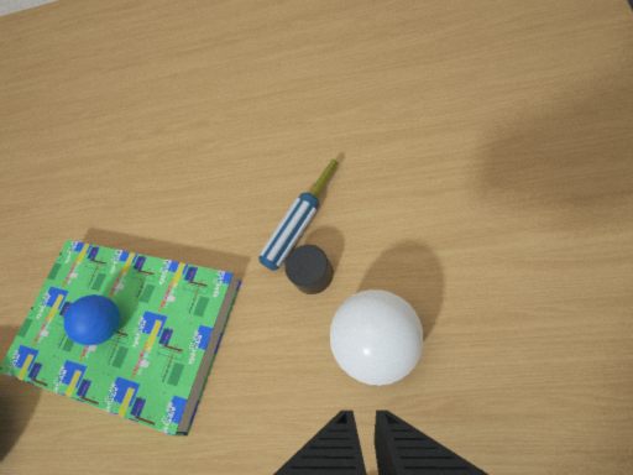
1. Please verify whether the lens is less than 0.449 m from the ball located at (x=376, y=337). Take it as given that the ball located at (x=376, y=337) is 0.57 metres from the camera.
no
